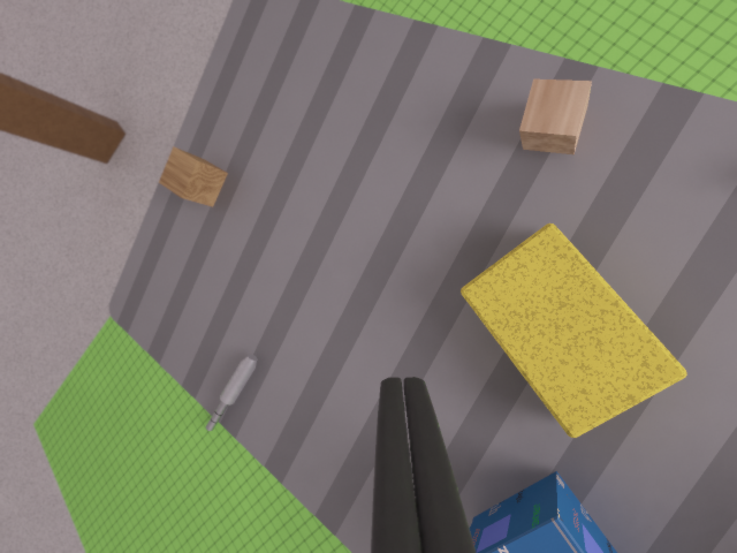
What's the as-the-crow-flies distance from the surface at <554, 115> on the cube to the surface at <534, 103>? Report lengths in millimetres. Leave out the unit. 12
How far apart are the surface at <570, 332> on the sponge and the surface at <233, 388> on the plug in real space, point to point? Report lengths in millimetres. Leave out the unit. 229
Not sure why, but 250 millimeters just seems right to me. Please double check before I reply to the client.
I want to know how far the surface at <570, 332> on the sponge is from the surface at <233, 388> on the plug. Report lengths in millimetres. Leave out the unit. 229
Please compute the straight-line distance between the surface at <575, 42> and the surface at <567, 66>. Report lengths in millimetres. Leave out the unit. 14
